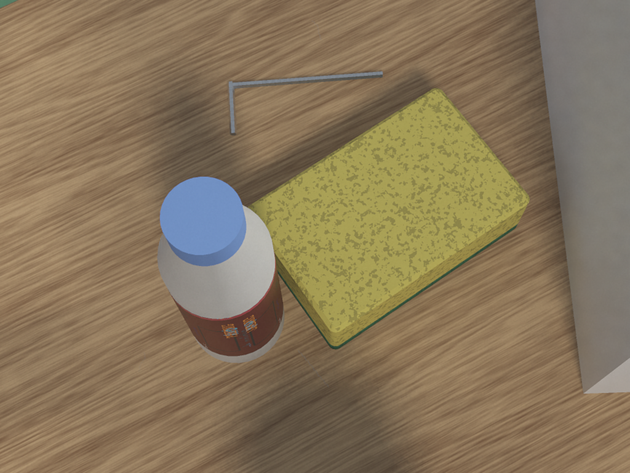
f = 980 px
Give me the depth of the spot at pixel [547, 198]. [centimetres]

roughly 50.2 cm

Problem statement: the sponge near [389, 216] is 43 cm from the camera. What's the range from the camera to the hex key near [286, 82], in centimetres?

roughly 48.9 cm

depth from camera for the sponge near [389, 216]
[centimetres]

43 cm

